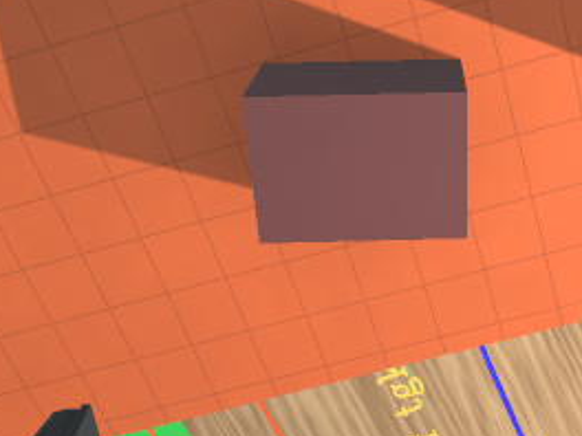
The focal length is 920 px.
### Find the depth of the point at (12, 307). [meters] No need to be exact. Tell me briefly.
Approximately 0.36 meters.

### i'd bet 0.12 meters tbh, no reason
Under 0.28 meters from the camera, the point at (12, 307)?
No.

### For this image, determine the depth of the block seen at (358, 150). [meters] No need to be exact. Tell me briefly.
Approximately 0.27 meters.

